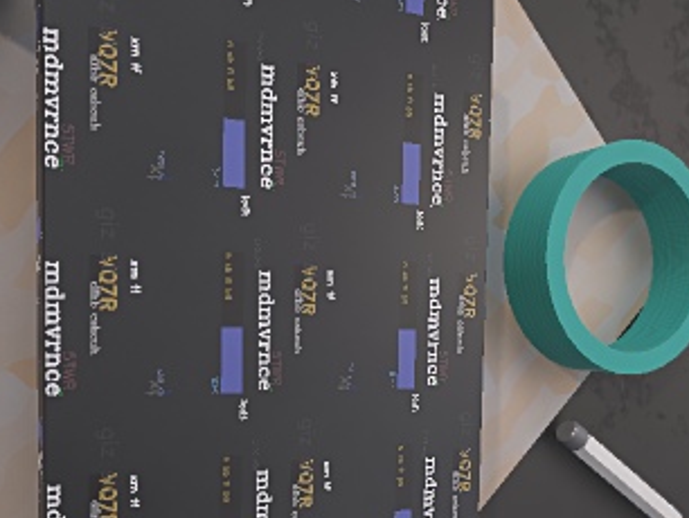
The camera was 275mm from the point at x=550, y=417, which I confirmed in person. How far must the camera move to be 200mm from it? 75mm
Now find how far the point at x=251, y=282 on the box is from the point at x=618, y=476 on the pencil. 188mm
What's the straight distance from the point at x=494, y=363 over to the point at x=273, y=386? 113mm
